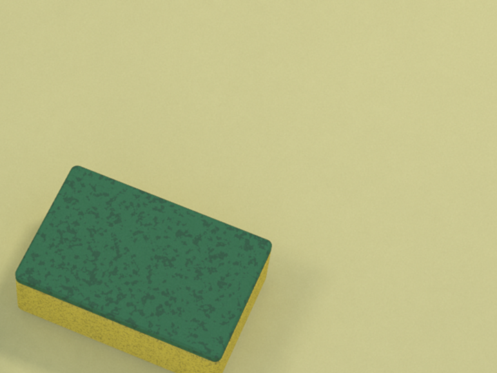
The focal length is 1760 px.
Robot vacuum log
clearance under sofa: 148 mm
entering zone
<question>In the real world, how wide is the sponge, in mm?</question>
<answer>76 mm.</answer>
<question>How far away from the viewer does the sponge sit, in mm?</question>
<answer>837 mm.</answer>
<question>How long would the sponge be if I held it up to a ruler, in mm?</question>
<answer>109 mm.</answer>
